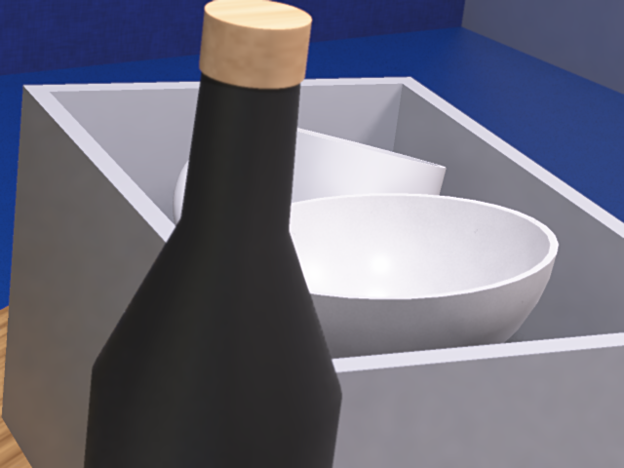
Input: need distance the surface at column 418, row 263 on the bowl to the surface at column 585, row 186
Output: 259.7 centimetres
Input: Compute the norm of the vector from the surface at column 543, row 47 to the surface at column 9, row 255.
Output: 167 centimetres
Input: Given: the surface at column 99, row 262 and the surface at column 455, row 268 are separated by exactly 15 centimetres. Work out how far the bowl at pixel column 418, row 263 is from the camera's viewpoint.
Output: 81.9 centimetres
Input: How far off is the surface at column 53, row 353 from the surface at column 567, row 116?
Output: 297.7 centimetres
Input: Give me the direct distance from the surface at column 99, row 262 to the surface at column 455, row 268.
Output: 15 centimetres
